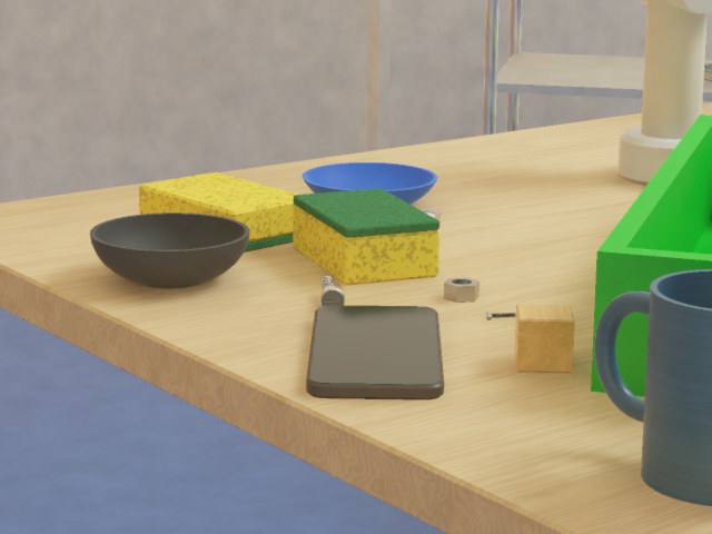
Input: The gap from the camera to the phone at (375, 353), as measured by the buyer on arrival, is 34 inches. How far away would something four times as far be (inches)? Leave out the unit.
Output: 136
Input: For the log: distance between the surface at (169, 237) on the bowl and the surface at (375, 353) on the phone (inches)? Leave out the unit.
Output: 8.1
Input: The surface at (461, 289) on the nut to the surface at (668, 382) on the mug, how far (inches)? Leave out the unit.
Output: 10.3
